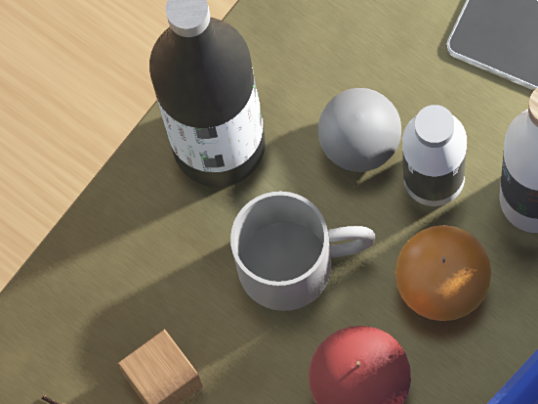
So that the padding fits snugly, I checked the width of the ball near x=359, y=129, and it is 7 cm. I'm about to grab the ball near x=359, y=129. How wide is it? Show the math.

Physical size ≈ 7.0 cm (given)
Answer: 7.0 cm
